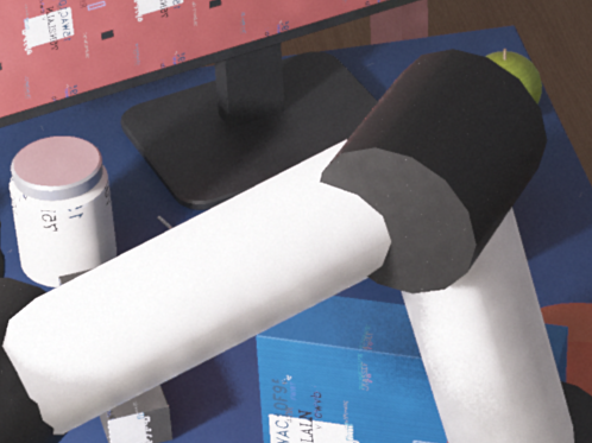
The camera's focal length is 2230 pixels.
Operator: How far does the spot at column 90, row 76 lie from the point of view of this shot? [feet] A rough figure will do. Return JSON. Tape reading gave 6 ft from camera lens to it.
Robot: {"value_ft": 6}
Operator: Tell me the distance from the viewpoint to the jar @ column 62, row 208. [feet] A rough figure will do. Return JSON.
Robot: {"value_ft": 6}
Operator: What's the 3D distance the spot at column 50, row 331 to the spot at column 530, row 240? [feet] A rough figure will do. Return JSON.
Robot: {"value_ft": 2}
